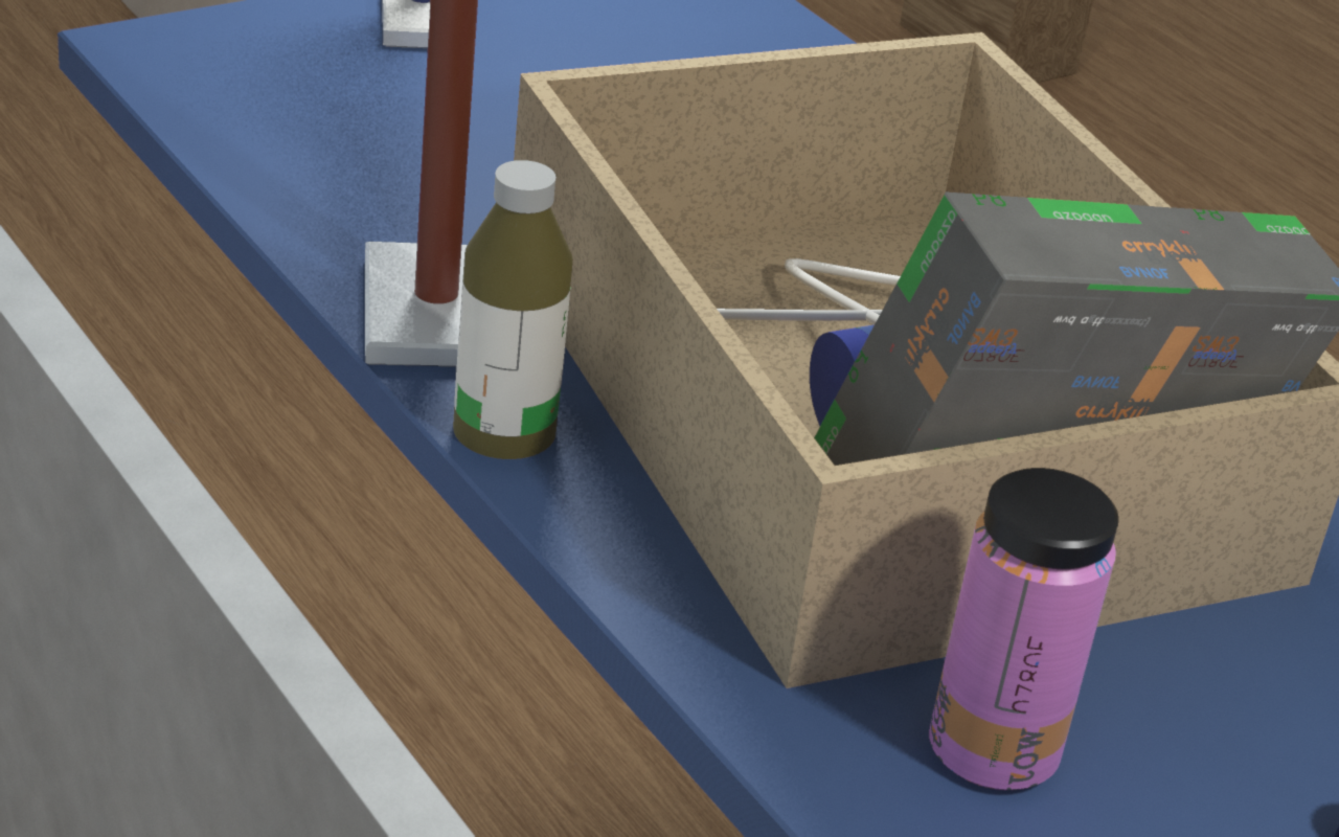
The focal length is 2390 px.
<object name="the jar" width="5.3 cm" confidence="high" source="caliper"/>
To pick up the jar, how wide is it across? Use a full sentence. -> Edge to edge, the jar spans 5.3 cm.
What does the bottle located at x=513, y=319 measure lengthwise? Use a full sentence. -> The overall length of the bottle located at x=513, y=319 works out to 14.1 cm.
